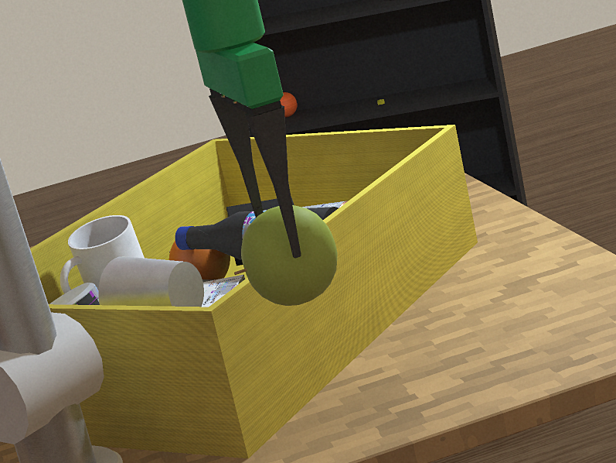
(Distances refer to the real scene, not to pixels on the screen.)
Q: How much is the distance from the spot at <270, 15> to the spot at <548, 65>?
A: Approximately 10.6 feet.
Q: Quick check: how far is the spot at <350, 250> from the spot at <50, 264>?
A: Approximately 1.3 feet.
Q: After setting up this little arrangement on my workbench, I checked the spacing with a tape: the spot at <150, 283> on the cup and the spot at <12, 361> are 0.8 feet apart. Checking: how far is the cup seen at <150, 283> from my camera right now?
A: Approximately 5.5 feet.
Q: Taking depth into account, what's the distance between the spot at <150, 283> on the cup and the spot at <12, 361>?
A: 0.8 feet.
